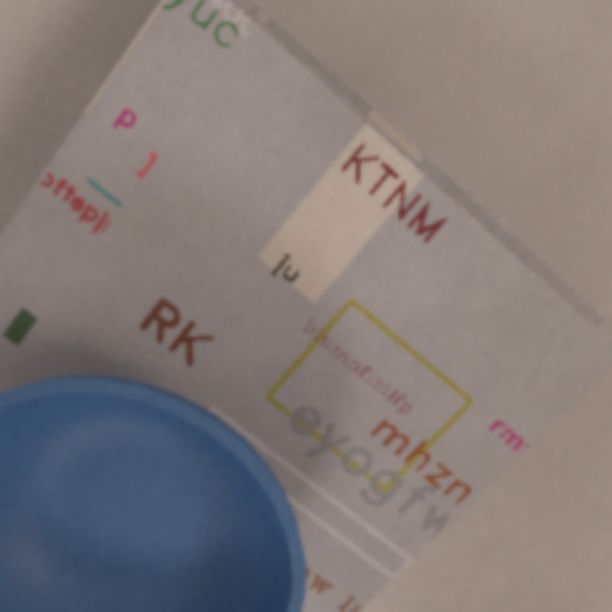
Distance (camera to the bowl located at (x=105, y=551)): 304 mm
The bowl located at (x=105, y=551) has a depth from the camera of 304 mm.
